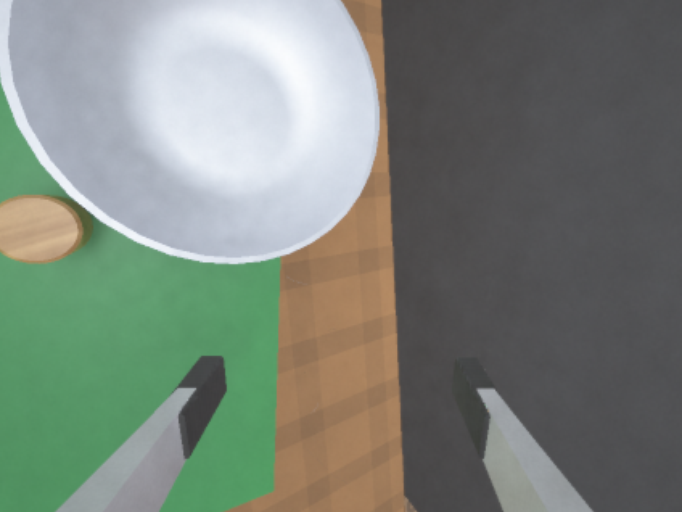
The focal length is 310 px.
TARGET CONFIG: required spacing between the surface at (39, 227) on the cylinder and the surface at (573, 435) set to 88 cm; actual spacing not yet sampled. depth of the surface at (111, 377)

17.2 cm.

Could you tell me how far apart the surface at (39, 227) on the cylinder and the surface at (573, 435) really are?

63.1 cm.

